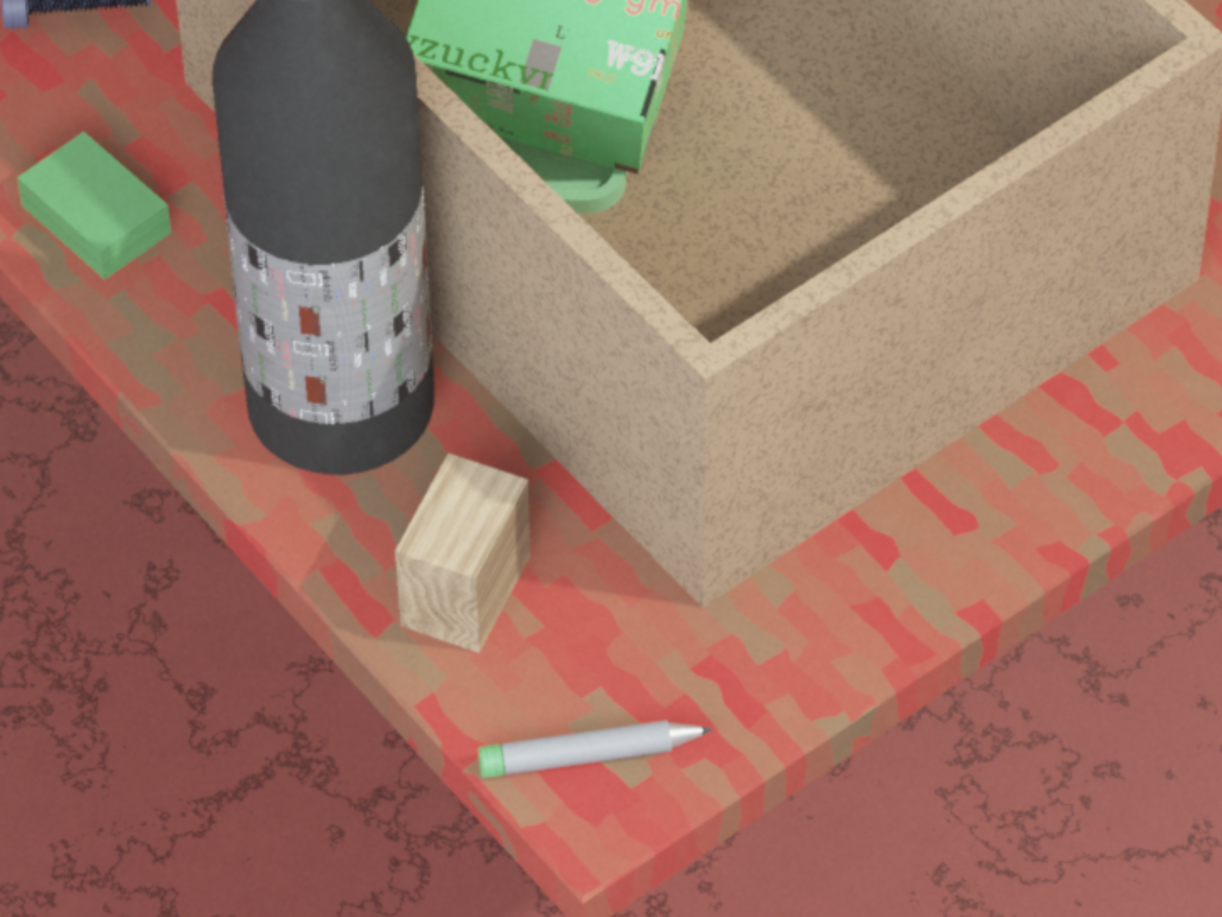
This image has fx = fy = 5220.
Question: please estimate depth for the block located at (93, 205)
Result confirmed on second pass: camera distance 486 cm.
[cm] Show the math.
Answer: Depth = 486.0 cm, as given
There's nothing to calculate: the depth is 486.0 cm.
